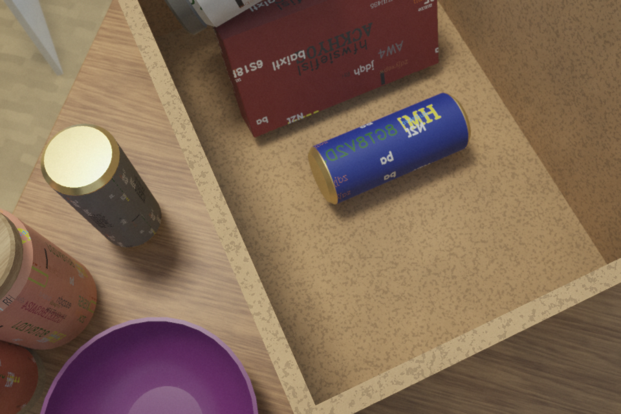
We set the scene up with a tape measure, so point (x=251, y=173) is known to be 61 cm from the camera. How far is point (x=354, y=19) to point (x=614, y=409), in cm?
It comes to 42.3 cm.
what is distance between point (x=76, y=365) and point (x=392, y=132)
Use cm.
I get 34 cm.
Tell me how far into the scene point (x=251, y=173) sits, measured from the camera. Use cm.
Depth: 61 cm.
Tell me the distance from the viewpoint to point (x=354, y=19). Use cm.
That's 56.1 cm.
